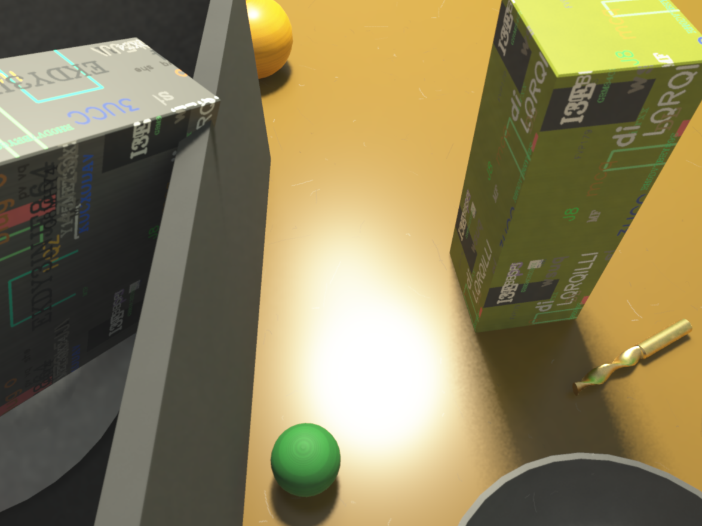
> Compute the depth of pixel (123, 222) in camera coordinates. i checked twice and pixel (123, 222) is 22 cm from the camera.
22 cm
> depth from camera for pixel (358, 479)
27.6 cm
